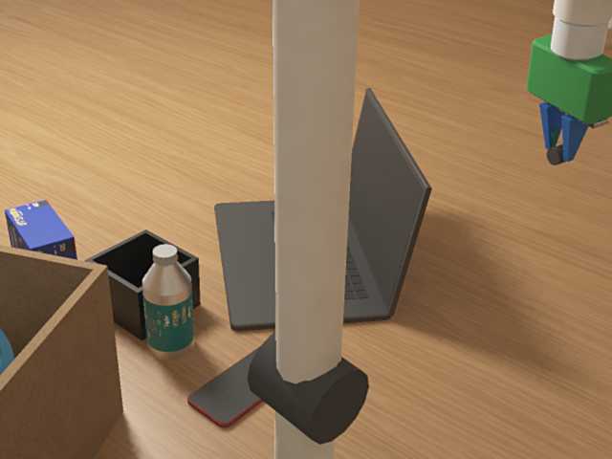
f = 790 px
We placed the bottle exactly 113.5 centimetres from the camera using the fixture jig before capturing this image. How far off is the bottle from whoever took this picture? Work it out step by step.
Distance from the camera = 113.5 cm (as stated)
So the depth is 113.5 cm.
